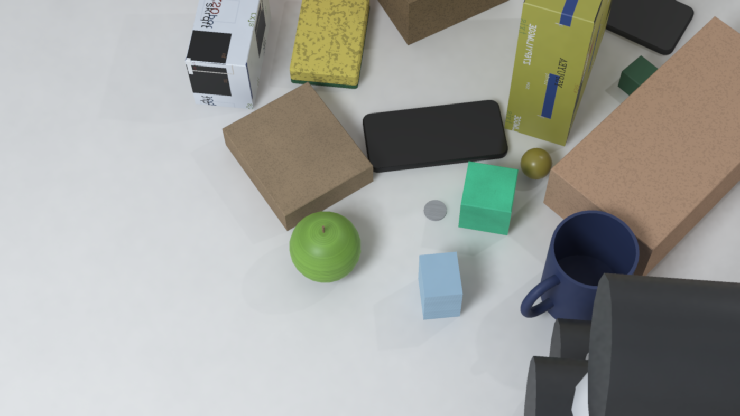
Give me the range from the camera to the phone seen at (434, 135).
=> 128.5 cm
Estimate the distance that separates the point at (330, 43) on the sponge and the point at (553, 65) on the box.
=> 26.3 cm
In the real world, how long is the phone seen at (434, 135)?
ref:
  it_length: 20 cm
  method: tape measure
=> 20 cm
